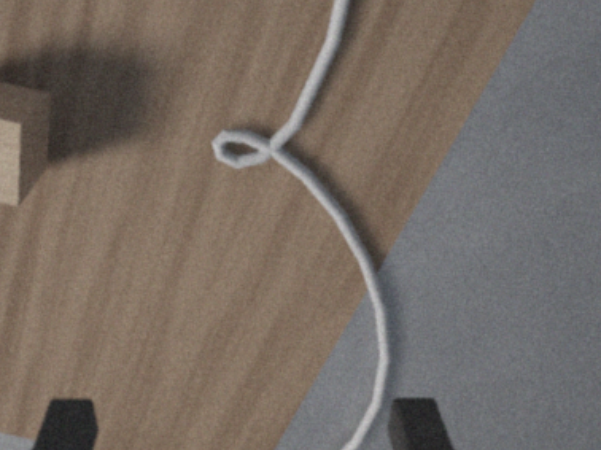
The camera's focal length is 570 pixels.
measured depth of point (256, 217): 22 cm
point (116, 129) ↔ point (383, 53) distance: 9.6 cm
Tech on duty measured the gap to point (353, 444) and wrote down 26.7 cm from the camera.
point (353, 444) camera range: 26.7 cm
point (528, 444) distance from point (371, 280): 13.2 cm
